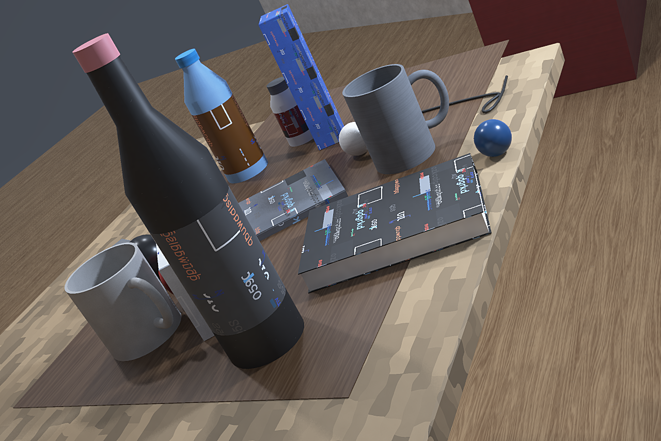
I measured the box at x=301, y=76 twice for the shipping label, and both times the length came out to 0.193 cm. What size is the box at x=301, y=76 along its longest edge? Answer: About 0.193 m, going by the photo. Is 0.193 cm a typo?
